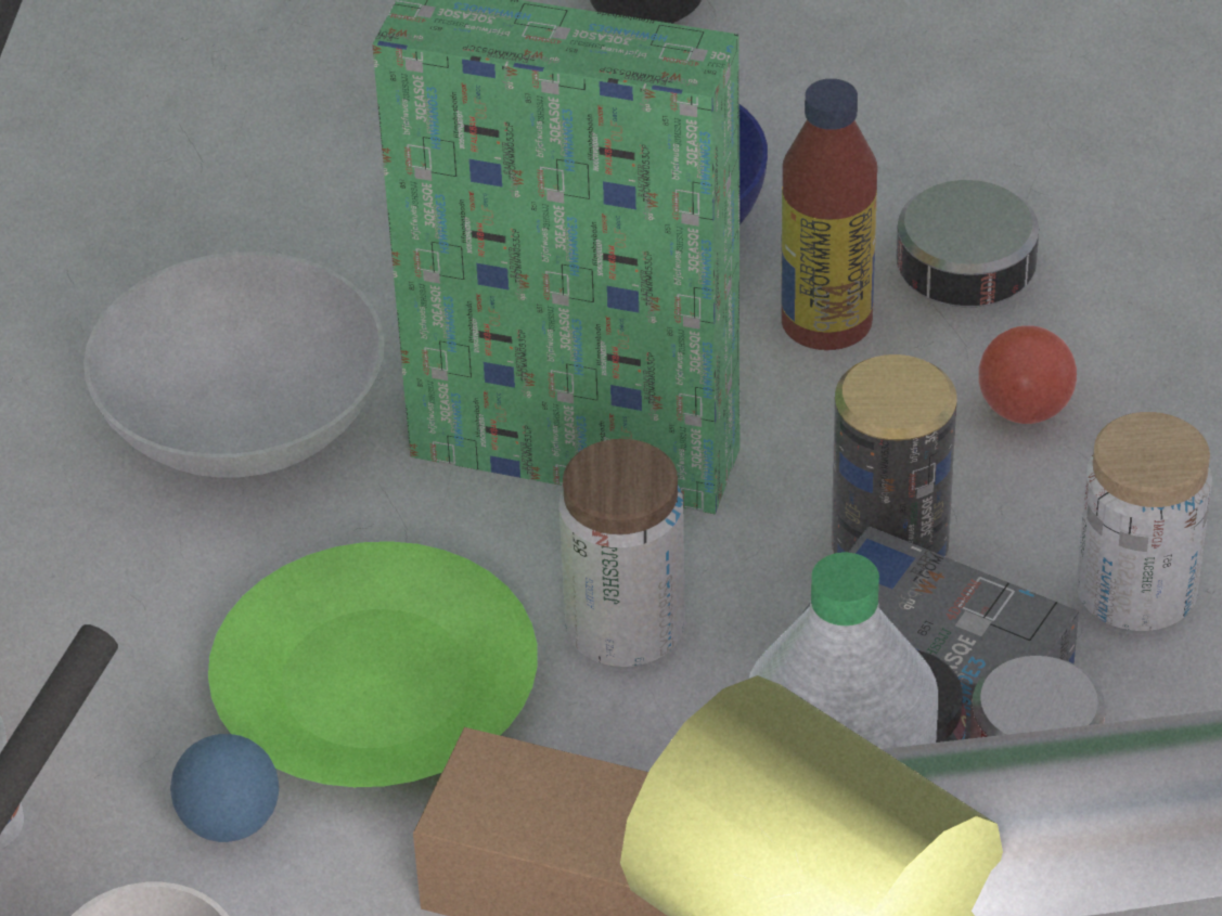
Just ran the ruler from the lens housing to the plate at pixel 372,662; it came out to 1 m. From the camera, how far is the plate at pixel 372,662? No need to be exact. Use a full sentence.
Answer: The camera sees the plate at pixel 372,662 at a depth of 1 m.
